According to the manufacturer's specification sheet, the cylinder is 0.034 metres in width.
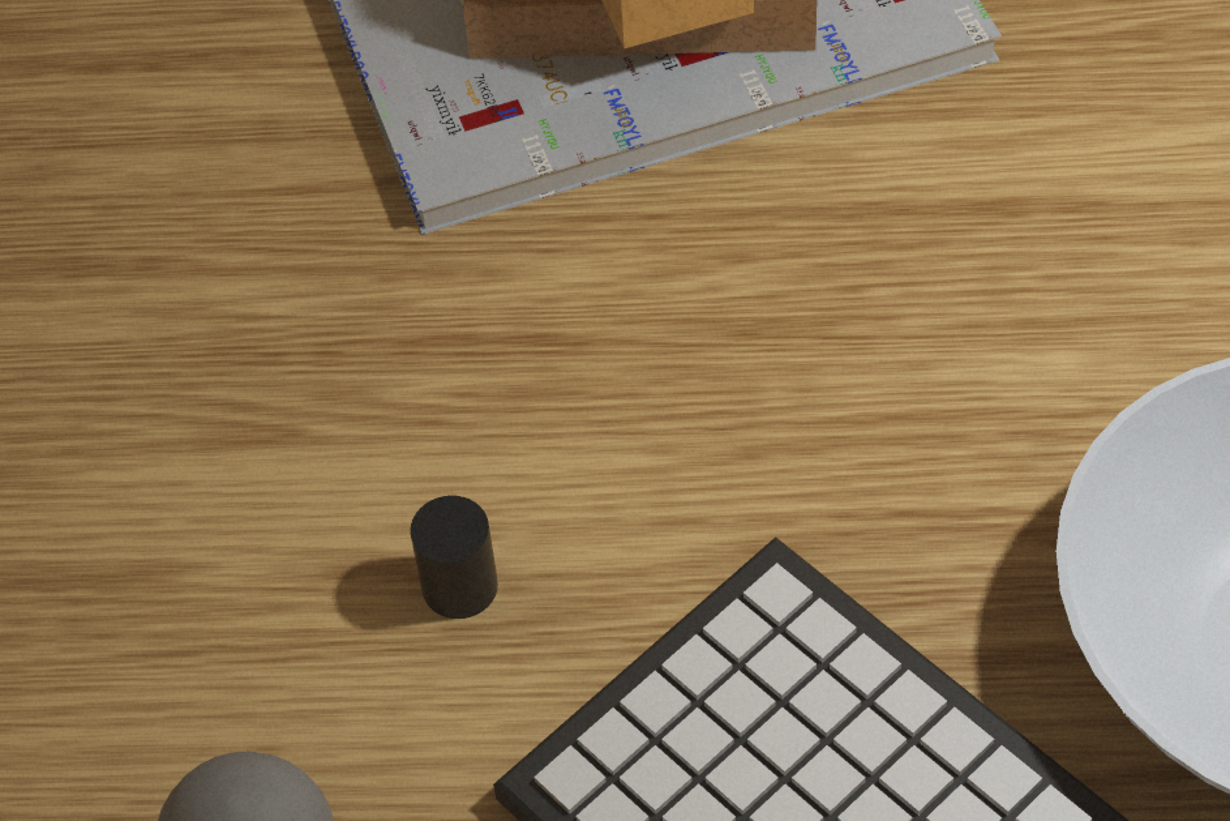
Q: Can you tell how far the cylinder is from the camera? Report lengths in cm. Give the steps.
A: Physical size = 3.4 cm (as stated)
Opposite edges: (416, 563), (492, 550)
Size in pixels = sqrt((492 - 416)**2 + (563 - 550)**2) = 77 px
Focal length ~ 2500 px
Distance from the camera = focal length * physical size / size in pixels = 2500 * 3.4 / 77 = 110.4 cm
